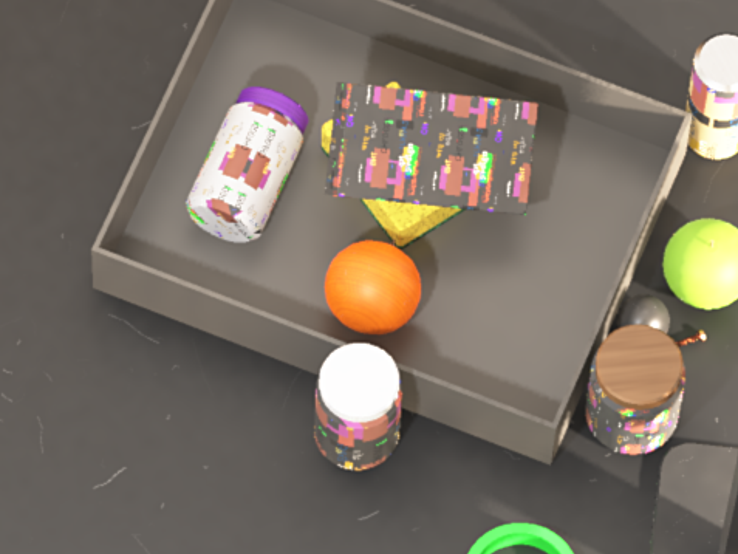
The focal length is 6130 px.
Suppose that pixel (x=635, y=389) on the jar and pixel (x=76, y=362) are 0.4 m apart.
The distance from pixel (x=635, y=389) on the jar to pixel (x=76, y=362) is 0.4 m.
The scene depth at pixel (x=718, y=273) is 4.28 m.
